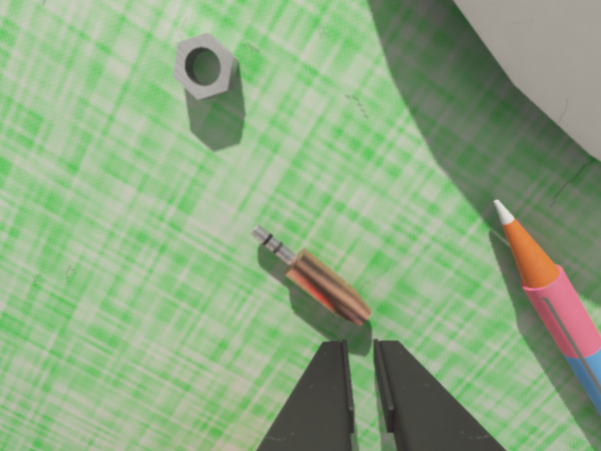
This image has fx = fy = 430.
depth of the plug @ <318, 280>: 110 mm
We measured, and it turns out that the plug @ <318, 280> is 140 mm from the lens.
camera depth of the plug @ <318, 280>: 140 mm
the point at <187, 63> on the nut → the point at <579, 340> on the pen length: 152 mm
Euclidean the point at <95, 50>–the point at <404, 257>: 120 mm
